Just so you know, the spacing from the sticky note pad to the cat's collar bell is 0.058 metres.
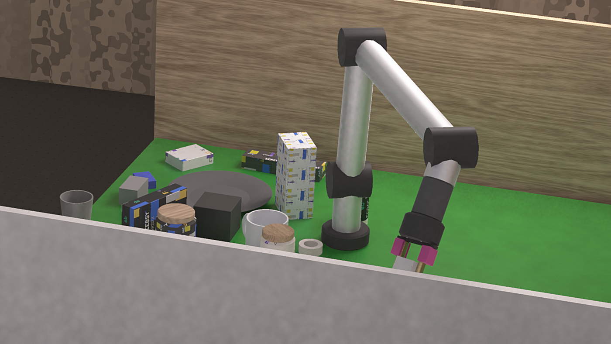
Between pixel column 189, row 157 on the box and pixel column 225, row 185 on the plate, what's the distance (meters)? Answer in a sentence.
The segment joining pixel column 189, row 157 on the box and pixel column 225, row 185 on the plate has a length of 0.14 metres.
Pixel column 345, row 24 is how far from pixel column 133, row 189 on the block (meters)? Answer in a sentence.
Going straight from pixel column 133, row 189 on the block to pixel column 345, row 24 covers 0.66 metres.
